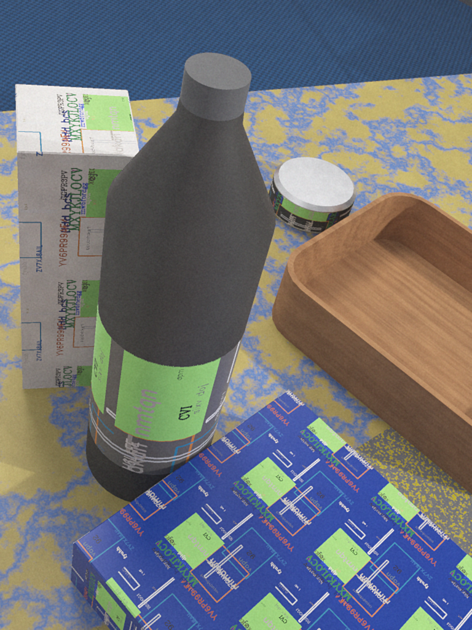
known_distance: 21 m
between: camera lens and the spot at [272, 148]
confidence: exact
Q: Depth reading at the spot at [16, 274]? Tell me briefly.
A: Looks like 0.66 m.
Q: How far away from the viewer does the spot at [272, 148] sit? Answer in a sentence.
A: About 0.856 m, going by the photo. Is 21 m a typo?
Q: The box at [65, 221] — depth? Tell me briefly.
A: About 0.469 m.
